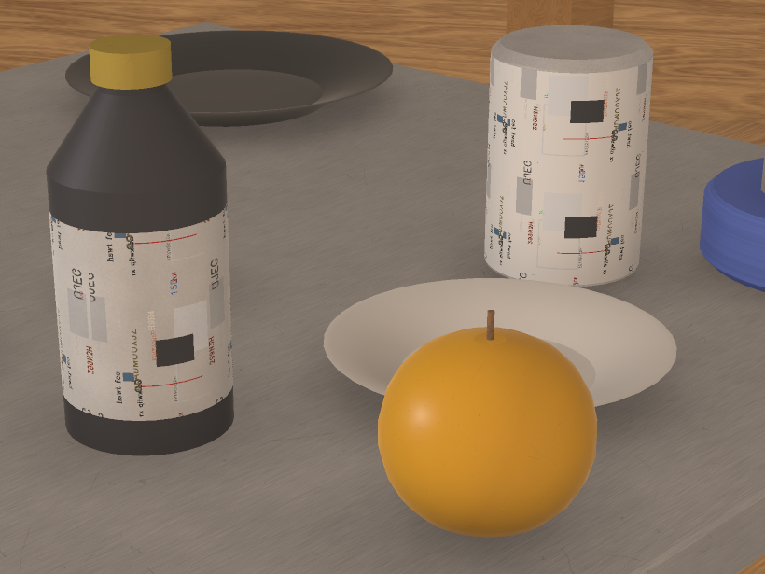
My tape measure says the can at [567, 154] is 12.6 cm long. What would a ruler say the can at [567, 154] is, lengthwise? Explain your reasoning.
Actual size ~ 12.6 cm (from the question)
No estimate is needed, so the answer is 12.6 cm.
